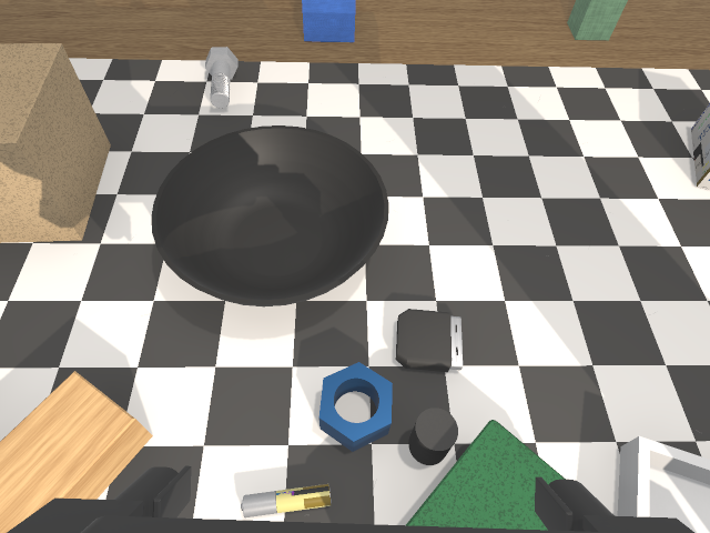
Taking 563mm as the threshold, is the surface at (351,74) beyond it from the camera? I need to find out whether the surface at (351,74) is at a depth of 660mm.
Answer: No
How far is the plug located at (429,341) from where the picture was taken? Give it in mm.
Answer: 303mm
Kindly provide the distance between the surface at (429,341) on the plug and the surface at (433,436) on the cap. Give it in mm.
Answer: 64mm
